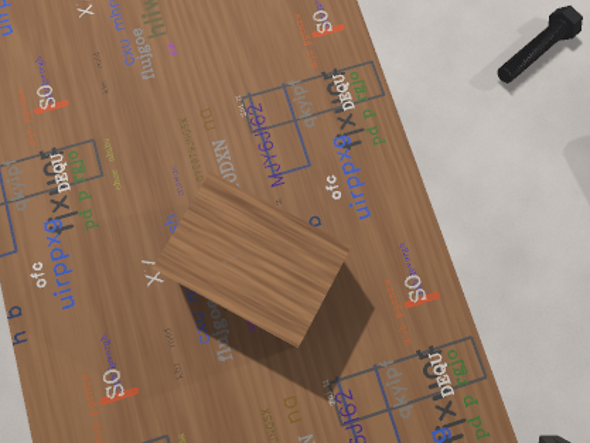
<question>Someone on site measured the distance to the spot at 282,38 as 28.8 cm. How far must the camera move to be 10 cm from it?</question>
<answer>18.8 cm</answer>
